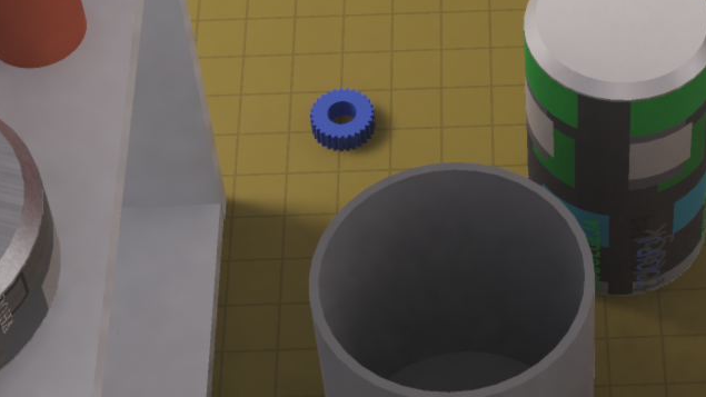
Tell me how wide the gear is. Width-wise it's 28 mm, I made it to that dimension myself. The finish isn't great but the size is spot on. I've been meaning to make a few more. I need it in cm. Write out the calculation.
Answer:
Actual size ≈ 2.8 cm (from the question)
There's nothing to calculate: the width is 2.8 cm.
